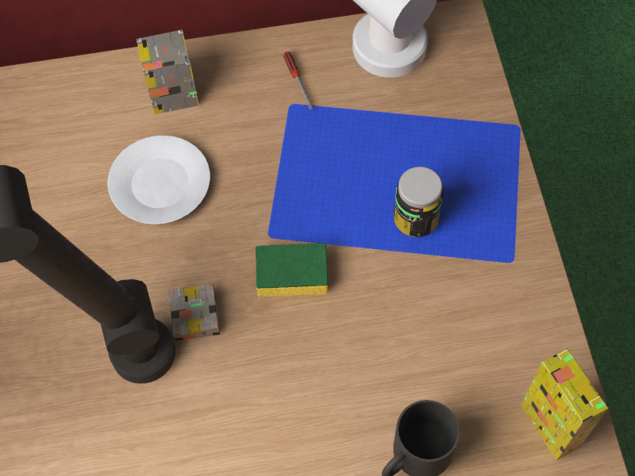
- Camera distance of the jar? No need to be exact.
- roughly 155 centimetres
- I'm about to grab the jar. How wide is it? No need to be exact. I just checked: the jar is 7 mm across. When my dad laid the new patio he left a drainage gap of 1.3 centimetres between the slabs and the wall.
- That 7 mm doesn't fit this picture. I'd estimate 7 centimetres.
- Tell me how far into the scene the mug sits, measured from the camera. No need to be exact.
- roughly 150 centimetres
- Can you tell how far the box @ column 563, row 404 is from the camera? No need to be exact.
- roughly 136 centimetres
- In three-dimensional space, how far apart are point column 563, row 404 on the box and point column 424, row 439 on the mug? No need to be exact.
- roughly 23 centimetres
